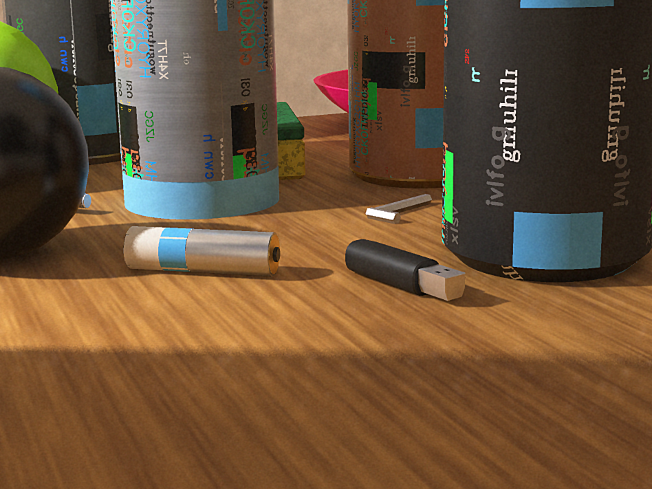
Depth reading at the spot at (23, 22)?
521 mm
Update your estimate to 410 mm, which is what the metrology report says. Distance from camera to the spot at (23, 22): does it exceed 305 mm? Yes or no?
yes
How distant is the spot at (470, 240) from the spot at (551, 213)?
22 mm
